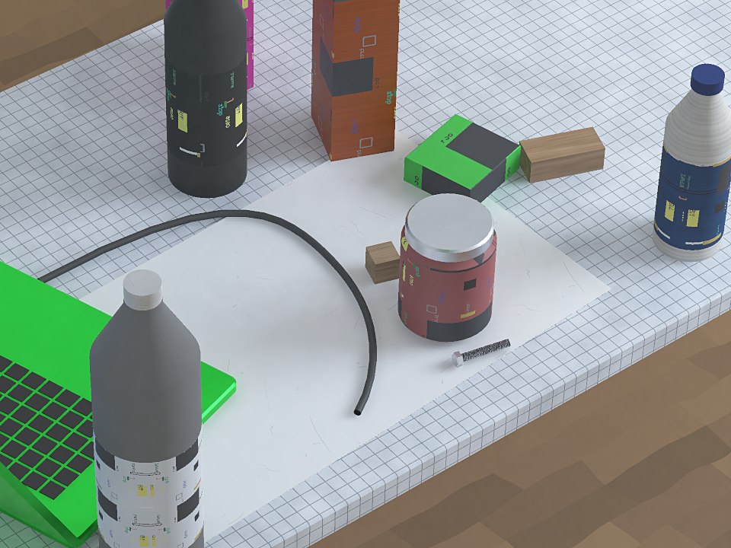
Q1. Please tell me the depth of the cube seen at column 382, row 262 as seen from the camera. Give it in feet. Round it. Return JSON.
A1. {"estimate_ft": 9}

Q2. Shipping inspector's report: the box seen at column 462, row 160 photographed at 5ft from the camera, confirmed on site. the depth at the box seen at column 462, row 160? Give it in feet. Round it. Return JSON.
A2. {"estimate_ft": 5}

